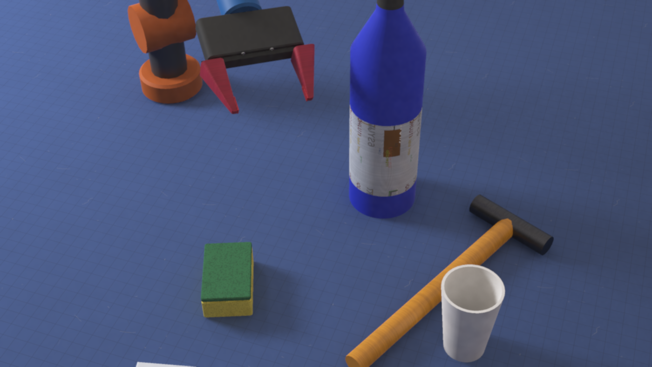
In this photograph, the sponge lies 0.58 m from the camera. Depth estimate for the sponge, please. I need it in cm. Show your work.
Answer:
Depth = 58.0 cm (given)
There's nothing to calculate: the depth is 58.0 cm.
